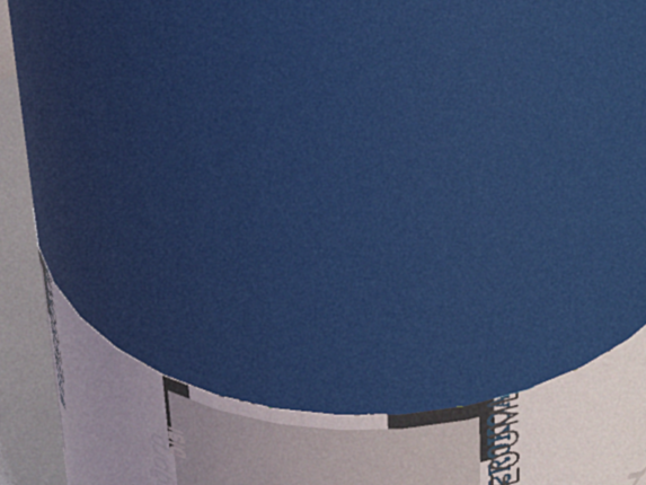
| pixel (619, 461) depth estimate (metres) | 0.42 |
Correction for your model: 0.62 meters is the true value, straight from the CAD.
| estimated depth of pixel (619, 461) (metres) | 0.62 |
